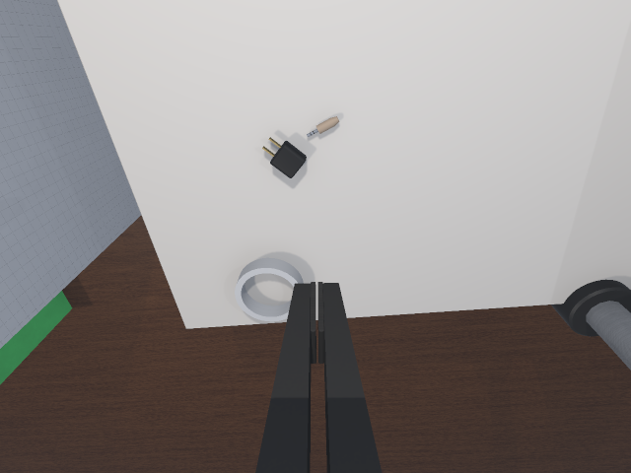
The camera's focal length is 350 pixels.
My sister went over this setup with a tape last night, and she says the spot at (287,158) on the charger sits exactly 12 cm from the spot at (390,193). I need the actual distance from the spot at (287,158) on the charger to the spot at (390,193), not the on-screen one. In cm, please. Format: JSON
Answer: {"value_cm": 12}
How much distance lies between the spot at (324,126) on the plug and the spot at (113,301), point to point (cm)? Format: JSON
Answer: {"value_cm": 127.5}
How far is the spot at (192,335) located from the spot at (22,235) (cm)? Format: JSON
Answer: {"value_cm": 90.8}
